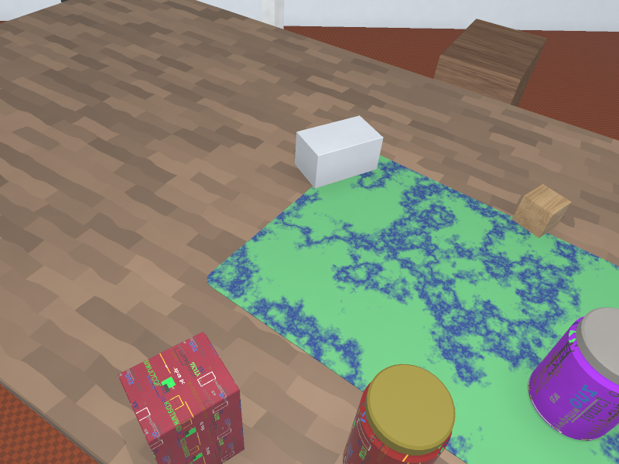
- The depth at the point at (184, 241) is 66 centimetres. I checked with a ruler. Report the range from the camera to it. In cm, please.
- 66 centimetres.
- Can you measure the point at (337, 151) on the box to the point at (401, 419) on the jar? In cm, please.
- 45 centimetres.
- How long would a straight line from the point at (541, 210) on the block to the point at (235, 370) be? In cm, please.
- 49 centimetres.
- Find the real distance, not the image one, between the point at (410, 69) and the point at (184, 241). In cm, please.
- 242 centimetres.
